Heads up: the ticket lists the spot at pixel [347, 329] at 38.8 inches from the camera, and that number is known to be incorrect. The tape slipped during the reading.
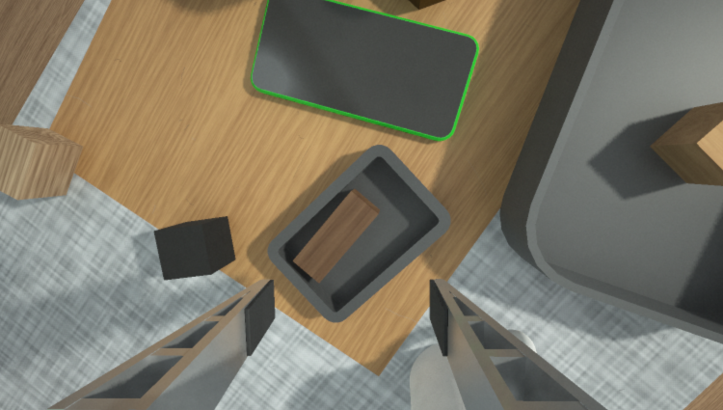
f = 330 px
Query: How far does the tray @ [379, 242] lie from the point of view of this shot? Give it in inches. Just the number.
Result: 9.5
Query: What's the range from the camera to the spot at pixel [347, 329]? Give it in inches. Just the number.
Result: 10.1
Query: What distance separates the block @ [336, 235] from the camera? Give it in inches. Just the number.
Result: 8.8
